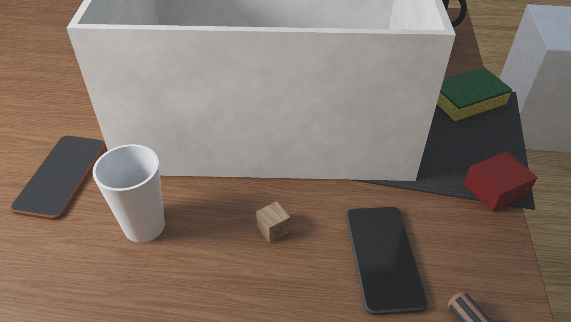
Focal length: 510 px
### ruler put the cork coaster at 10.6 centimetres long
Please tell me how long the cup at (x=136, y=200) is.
11.5 centimetres.

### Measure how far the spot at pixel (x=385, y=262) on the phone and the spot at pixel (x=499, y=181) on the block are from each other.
18.4 centimetres.

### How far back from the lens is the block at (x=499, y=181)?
62.9 centimetres.

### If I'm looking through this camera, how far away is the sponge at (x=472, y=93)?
75.9 centimetres.

